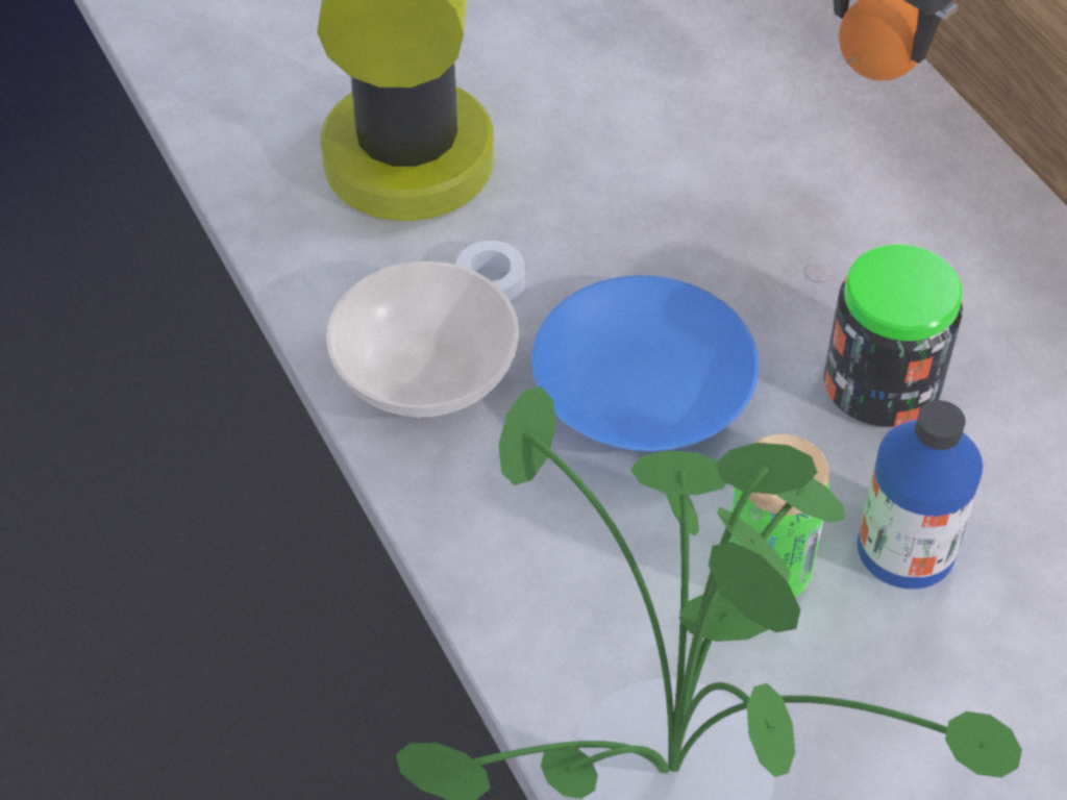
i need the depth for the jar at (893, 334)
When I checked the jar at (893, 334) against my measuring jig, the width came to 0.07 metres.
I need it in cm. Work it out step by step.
Real size ≈ 7.0 cm (from the question)
Opposite edges: (832, 323), (954, 347)
Apparent size = √((954 - 832)² + (347 - 323)²) = 124 px
Focal length ≈ 1900 px
Depth = focal length · real size / apparent size = 1900 · 7.0 / 124 = 107.3 cm
